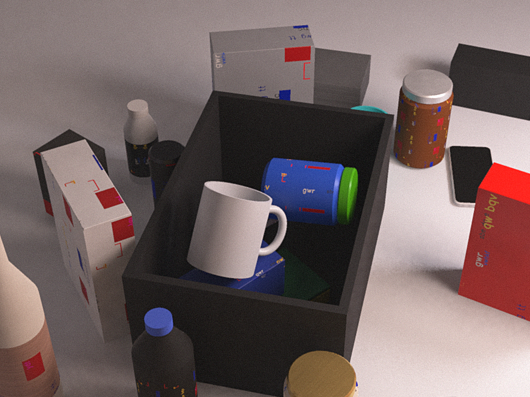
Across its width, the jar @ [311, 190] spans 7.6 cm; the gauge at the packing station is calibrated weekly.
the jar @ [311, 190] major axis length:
12 cm
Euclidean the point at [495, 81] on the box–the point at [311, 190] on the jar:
53.8 cm
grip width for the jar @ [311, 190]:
7.6 cm
